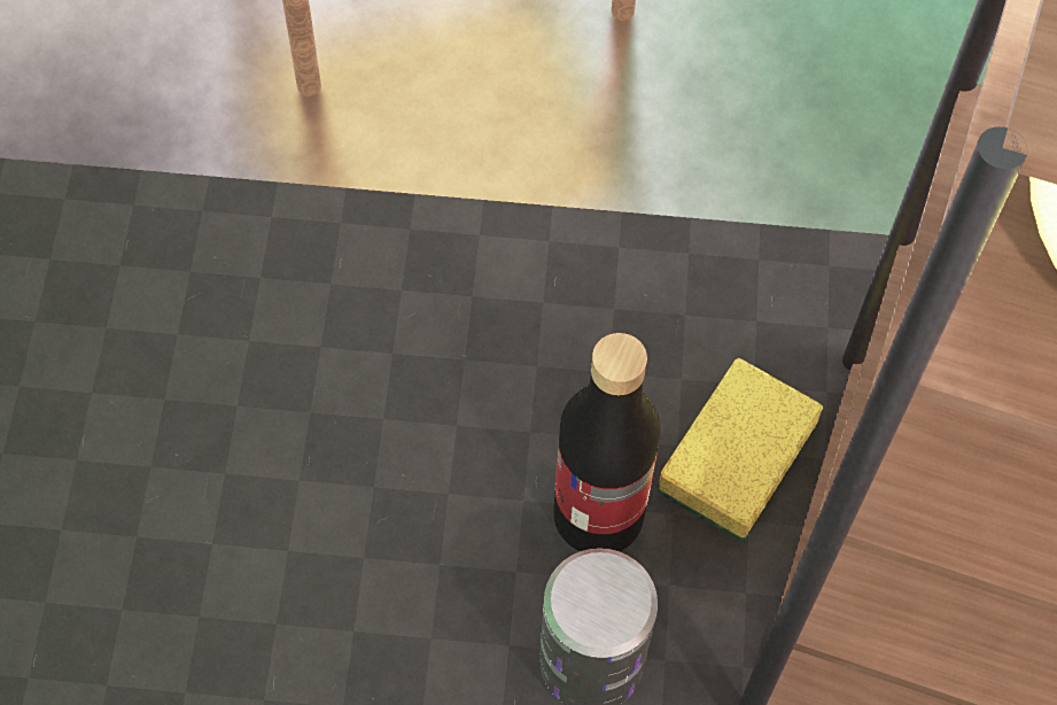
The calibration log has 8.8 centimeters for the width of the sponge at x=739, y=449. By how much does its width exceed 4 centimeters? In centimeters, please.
4.8 centimeters
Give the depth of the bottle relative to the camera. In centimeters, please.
138.7 centimeters
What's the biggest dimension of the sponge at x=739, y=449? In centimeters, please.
14.1 centimeters
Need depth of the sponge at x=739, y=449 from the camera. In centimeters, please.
156.8 centimeters
